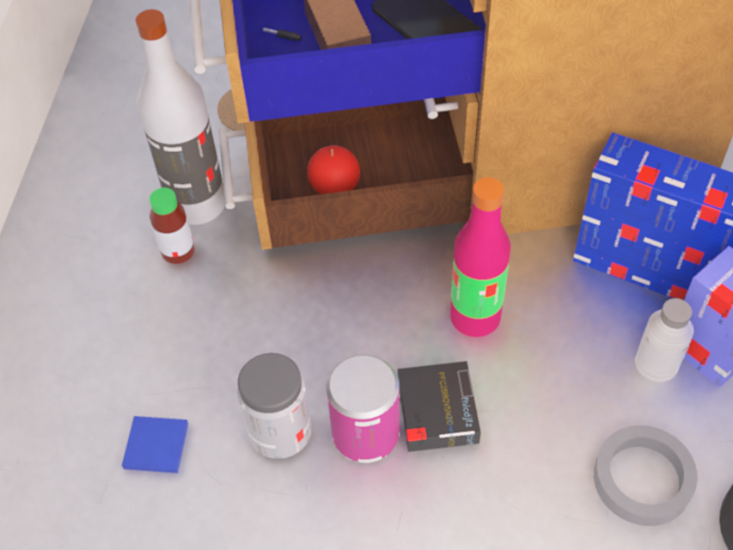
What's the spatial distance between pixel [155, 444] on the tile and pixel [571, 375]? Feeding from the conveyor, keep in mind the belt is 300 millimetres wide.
469 millimetres

